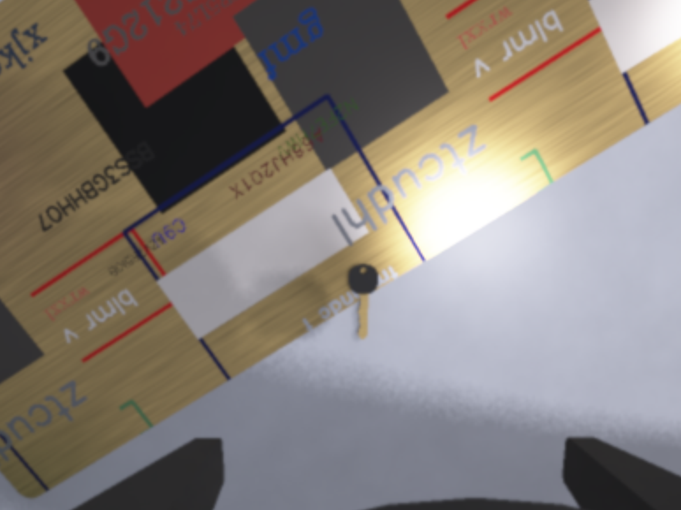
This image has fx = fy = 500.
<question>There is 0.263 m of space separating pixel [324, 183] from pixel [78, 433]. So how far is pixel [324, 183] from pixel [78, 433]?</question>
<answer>0.263 m</answer>
